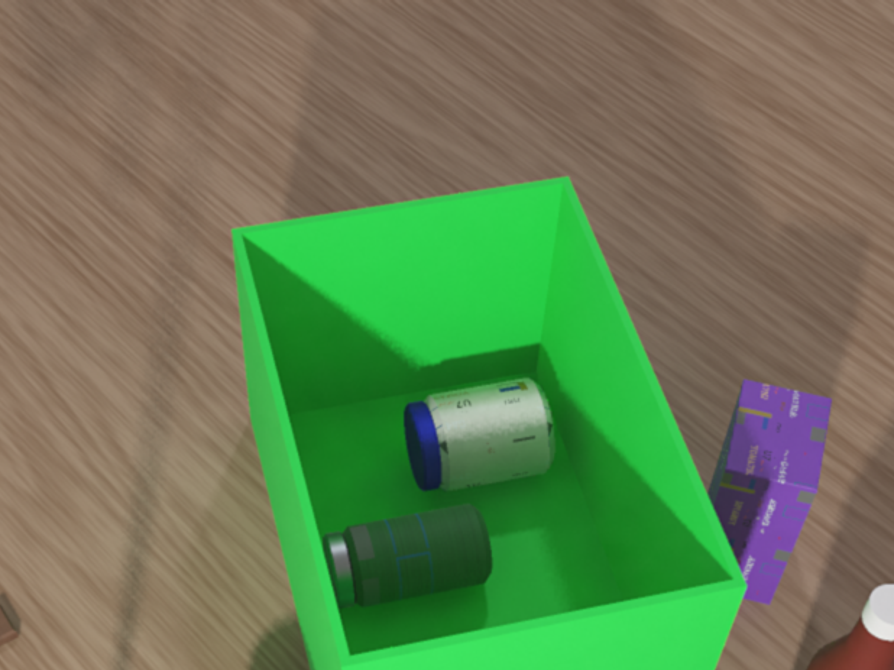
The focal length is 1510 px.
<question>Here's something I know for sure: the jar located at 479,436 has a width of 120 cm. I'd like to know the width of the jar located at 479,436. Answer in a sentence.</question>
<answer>That 120 cm doesn't fit this picture. I'd estimate 7.6 cm.</answer>
